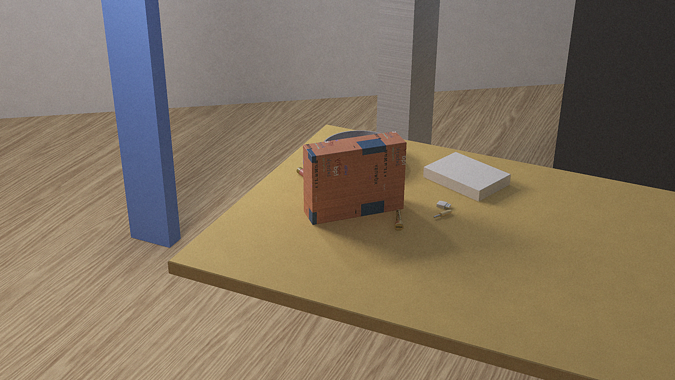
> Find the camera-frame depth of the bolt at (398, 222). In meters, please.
1.74
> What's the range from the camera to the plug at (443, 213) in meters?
1.79
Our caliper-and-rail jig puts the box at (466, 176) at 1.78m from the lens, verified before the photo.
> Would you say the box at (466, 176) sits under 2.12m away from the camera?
Yes.
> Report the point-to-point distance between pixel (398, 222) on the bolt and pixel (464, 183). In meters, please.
0.2
